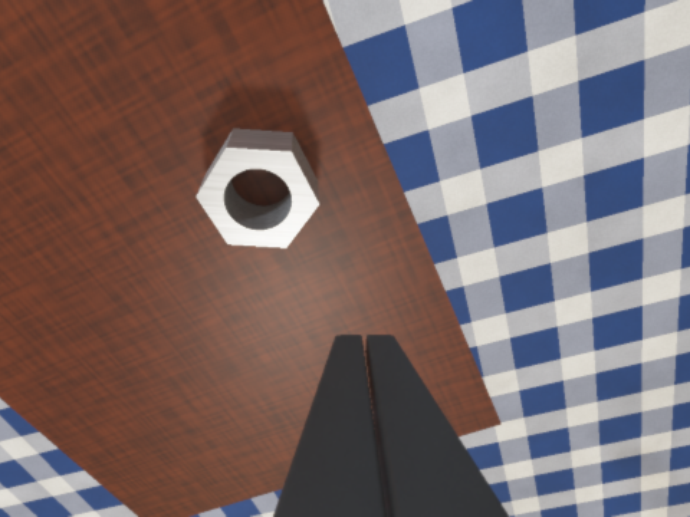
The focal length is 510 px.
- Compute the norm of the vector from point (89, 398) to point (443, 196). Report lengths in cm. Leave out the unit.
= 20.6
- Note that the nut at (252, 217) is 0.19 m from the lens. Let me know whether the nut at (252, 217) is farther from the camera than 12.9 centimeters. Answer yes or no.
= yes
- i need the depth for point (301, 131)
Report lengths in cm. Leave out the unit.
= 18.5
